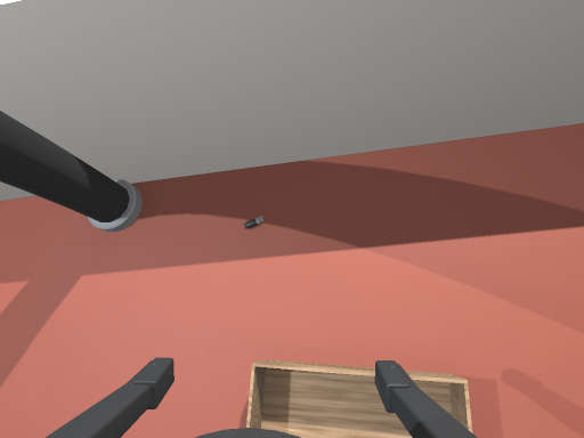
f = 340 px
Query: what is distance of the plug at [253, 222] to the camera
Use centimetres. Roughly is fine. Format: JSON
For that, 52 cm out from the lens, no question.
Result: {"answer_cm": 52}
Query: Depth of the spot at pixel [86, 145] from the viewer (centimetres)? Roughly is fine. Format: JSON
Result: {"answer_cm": 63}
